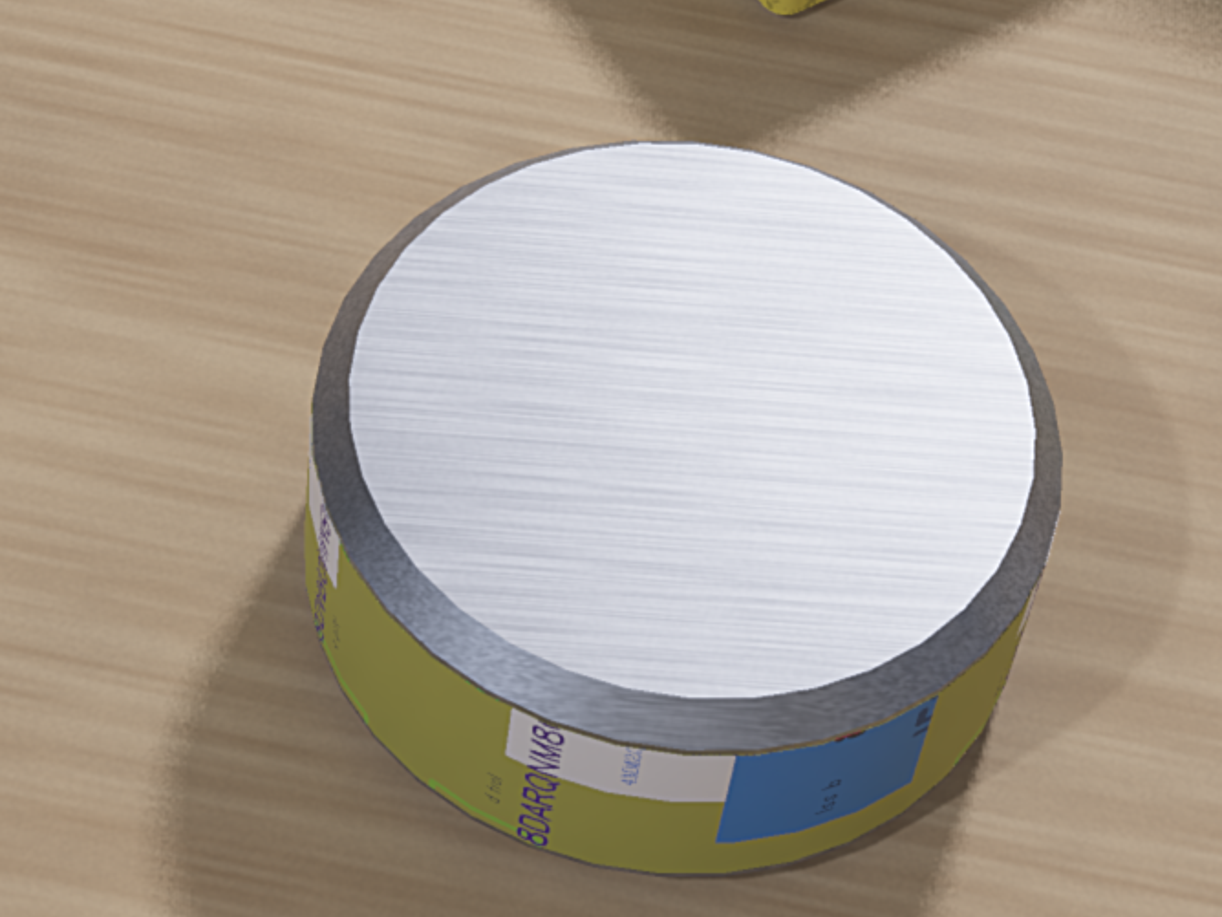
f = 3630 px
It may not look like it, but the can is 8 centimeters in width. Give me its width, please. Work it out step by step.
Physical size = 8.0 cm (from the question)
No estimate is needed, so the answer is 8.0 cm.
